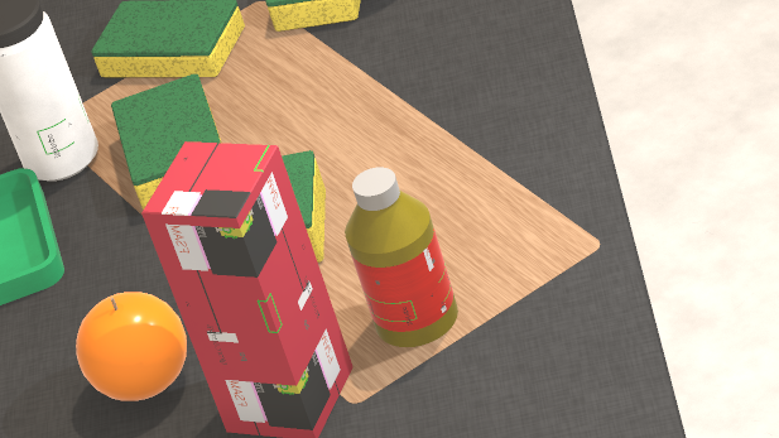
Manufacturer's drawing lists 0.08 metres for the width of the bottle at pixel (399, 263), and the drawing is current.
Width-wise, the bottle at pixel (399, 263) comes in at 0.08 metres.
